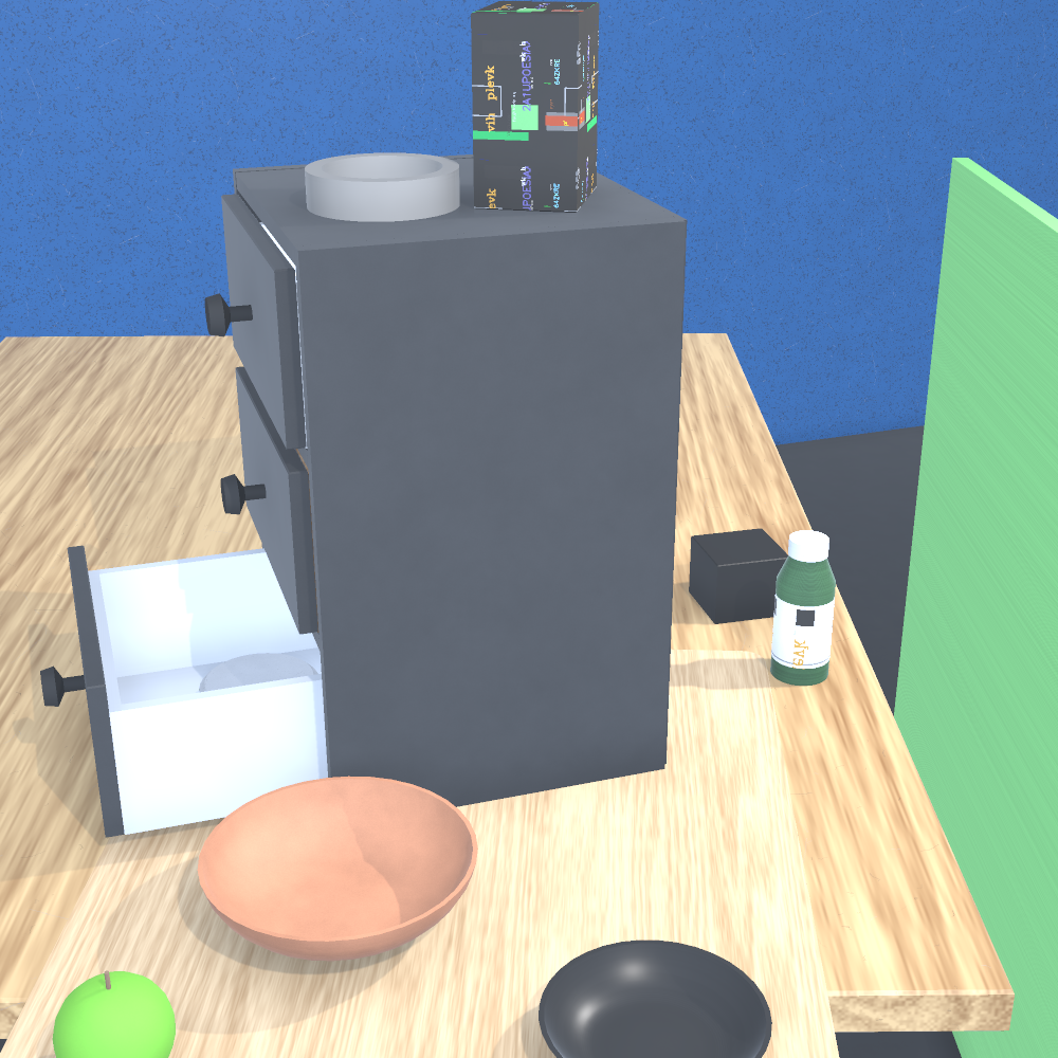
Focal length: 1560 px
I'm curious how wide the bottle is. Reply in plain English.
About 1.7 inches.

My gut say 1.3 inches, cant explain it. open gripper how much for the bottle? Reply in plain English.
Roughly 1.7 inches.

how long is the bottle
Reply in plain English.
Around 4.8 inches, longest side.

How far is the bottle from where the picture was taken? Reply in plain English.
That's 46.4 inches.

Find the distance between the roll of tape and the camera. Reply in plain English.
The camera is 36.9 inches from the roll of tape.

